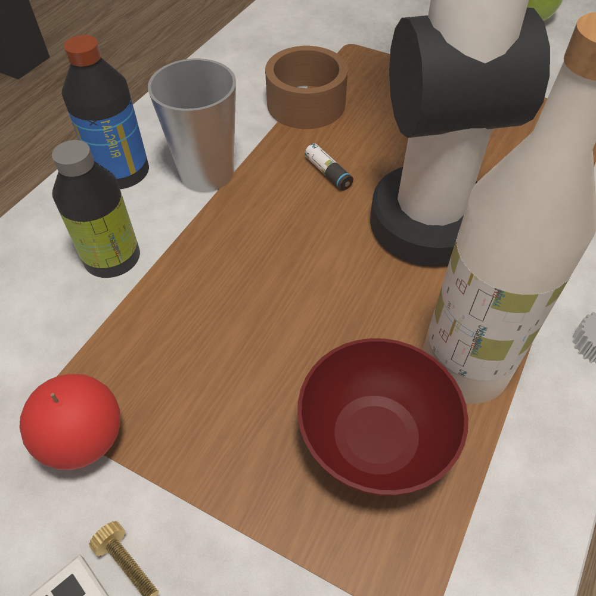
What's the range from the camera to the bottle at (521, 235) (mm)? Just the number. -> 339
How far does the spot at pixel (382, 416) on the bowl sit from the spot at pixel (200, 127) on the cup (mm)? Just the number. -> 312
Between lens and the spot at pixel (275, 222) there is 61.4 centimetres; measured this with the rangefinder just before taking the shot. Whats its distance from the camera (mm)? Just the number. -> 614
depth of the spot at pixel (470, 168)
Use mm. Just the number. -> 512
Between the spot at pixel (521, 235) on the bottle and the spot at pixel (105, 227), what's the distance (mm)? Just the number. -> 349
